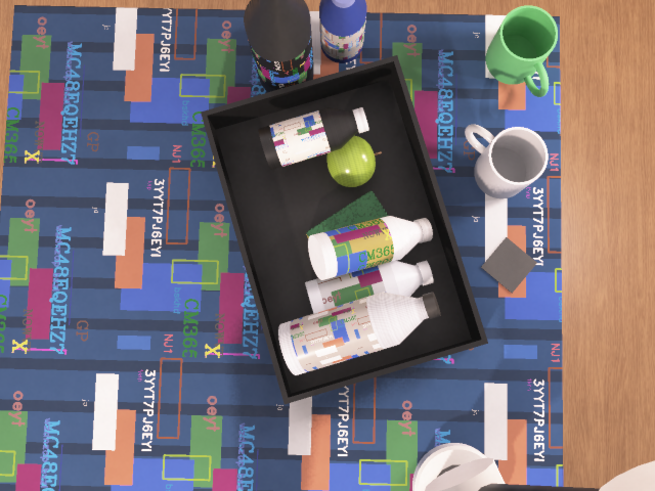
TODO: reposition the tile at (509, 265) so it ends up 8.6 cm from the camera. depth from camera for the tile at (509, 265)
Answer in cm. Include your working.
Actual span ≈ 5.2 cm
Opposite edges: (493, 252), (524, 277)
Span in the image = √((524 - 493)² + (277 - 252)²) = 40 px
Focal length ≈ 810 px
Depth = focal length · actual span / span in the image = 810 · 5.2 / 40 = 105.3 cm
